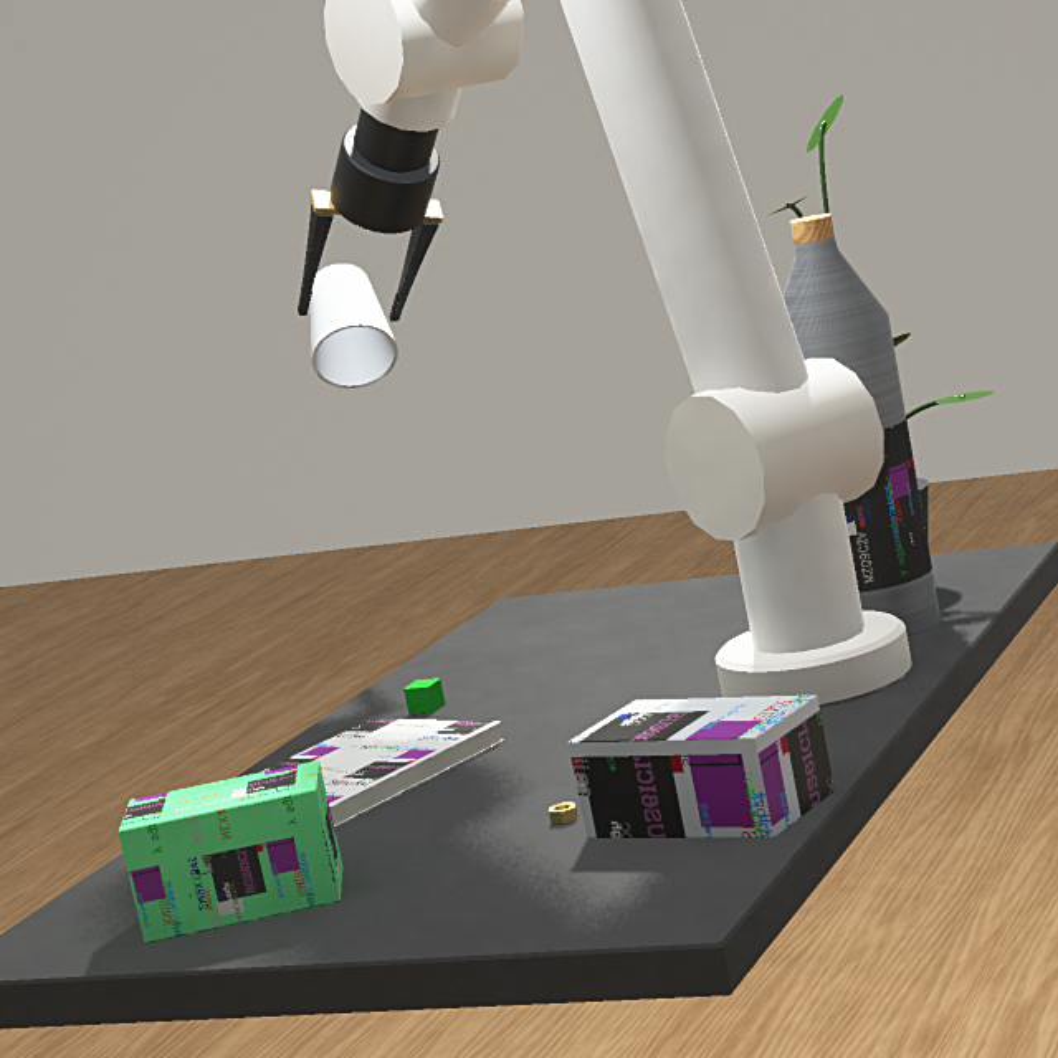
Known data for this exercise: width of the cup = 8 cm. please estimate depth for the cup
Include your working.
Physical size = 8.0 cm (given)
Opposite edges: (311, 326), (387, 326)
Apparent size = 387 − 311 = 76 px
Focal length ≈ 2670 px
Distance = focal length × physical size / apparent size = 2670 × 8.0 / 76 = 281.1 cm
